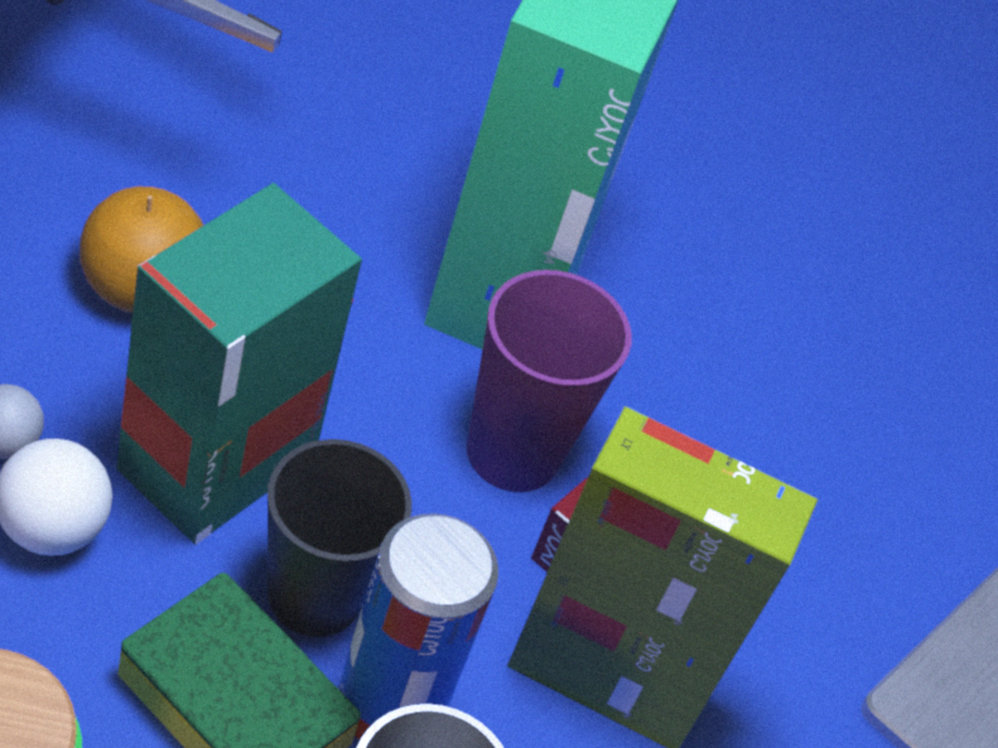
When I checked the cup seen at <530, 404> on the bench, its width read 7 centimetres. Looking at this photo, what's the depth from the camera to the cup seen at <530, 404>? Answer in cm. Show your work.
True size = 7.0 cm (given)
Edges: (478, 371), (605, 393)
Apparent size = √((605 - 478)² + (393 - 371)²) = 129 px
Focal length ≈ 2010 px
Depth = focal length · true size / apparent size = 2010 · 7.0 / 129 = 109.1 cm
